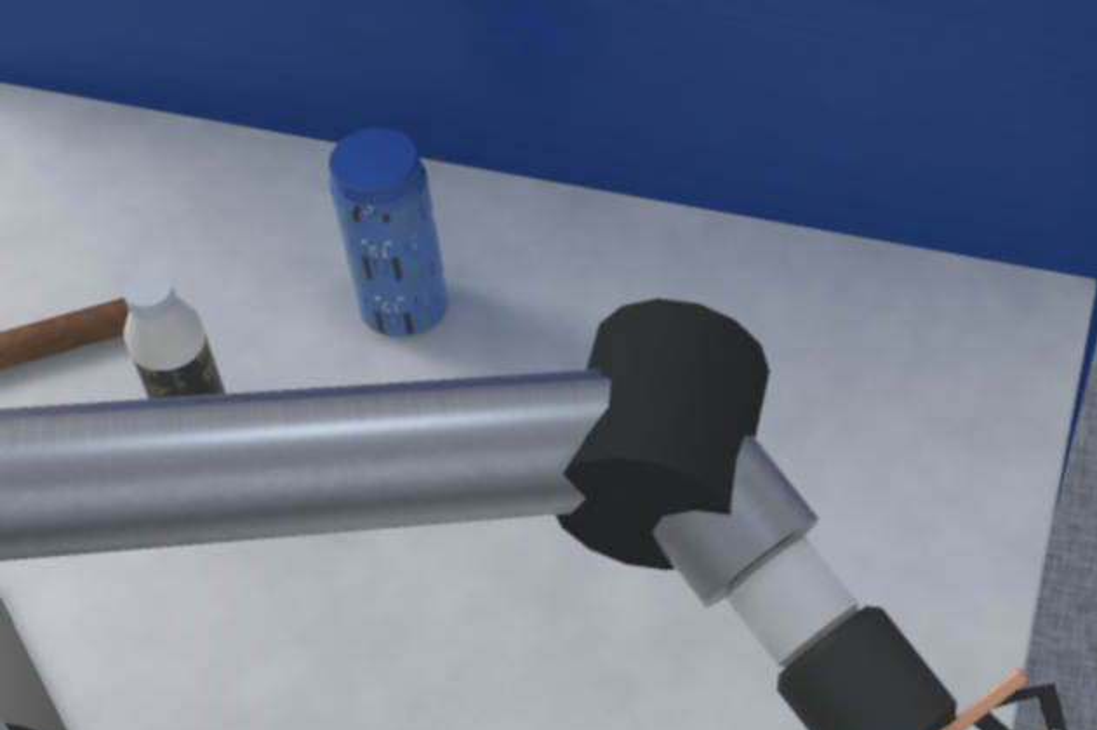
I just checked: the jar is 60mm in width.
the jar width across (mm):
60
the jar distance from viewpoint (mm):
1220
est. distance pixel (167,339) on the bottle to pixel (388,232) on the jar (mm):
155
